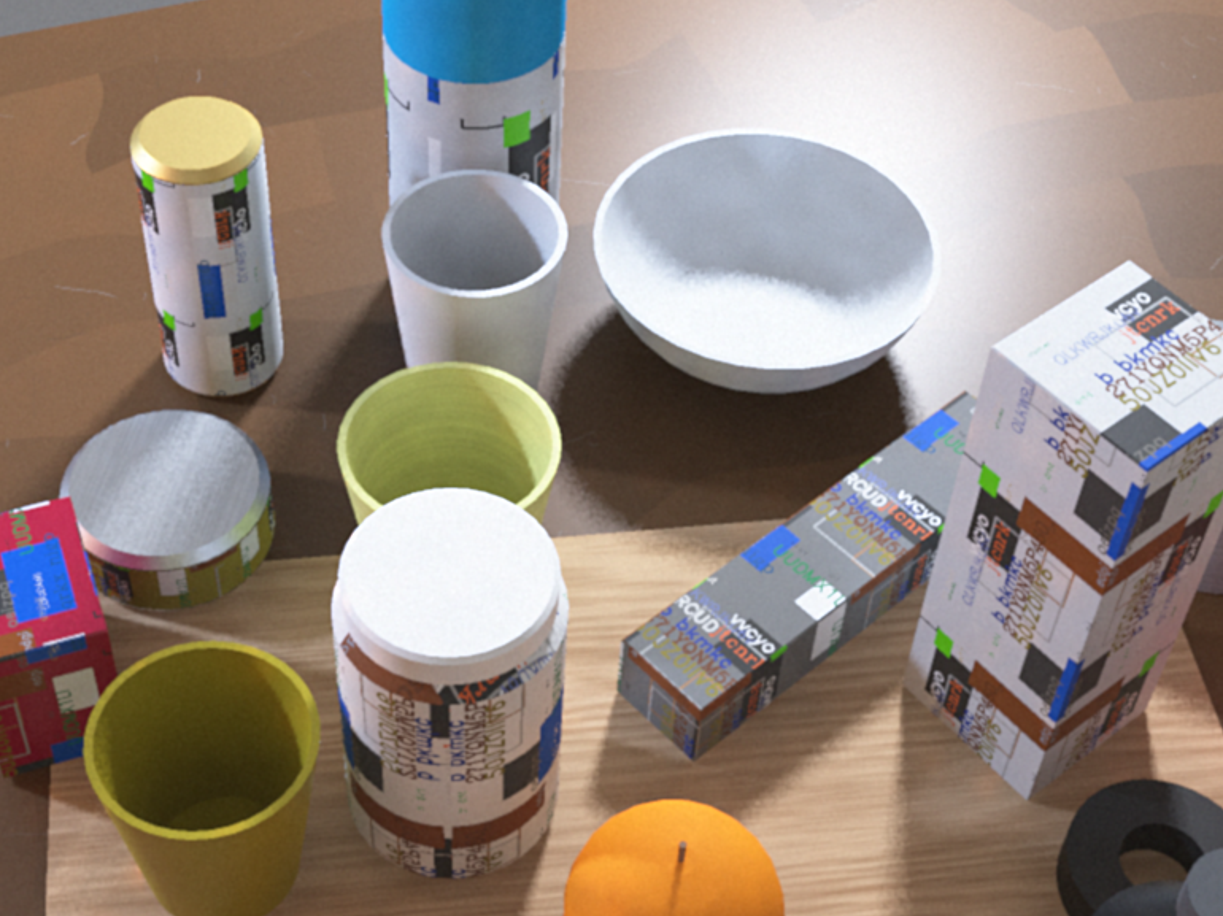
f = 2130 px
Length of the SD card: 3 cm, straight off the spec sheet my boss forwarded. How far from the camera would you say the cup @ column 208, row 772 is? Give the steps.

Physical size ≈ 7.7 cm
Endpoints: (86, 764), (309, 799)
Size in pixels = √((309 − 86)² + (799 − 764)²) = 226 px
Depth = focal length × physical size ÷ size in pixels = 2130 × 7.7 ÷ 226 = 72.6 cm
